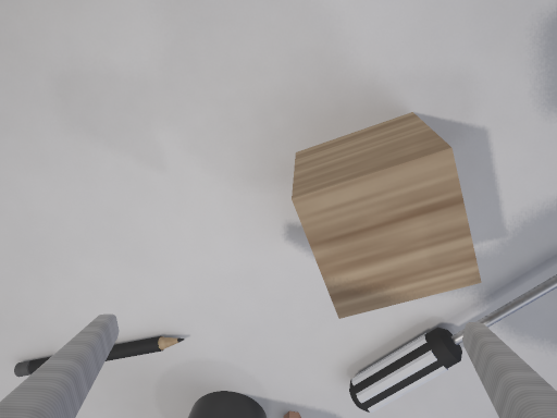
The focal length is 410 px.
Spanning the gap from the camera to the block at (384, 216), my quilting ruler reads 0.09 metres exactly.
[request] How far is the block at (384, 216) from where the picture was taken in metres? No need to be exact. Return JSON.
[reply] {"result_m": 0.09}
